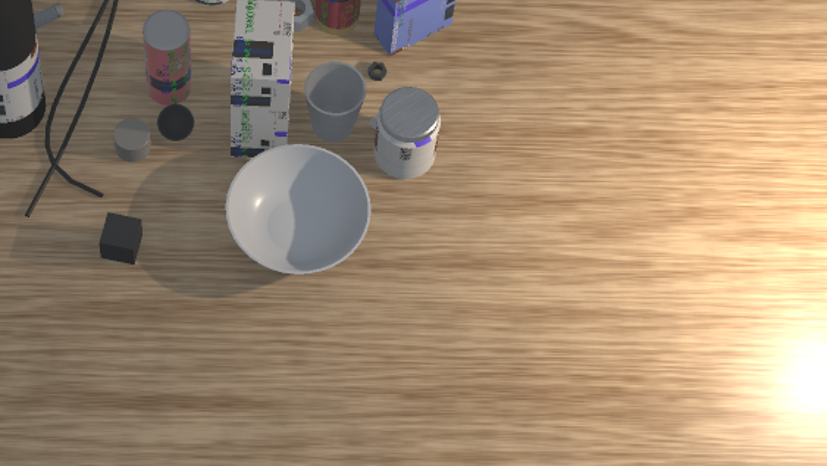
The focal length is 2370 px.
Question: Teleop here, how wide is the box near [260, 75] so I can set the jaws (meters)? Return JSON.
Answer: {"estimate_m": 0.06}

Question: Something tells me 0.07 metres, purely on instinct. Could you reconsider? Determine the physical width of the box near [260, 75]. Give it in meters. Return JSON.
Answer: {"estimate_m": 0.06}

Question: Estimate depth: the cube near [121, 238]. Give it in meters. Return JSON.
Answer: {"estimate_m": 2.62}

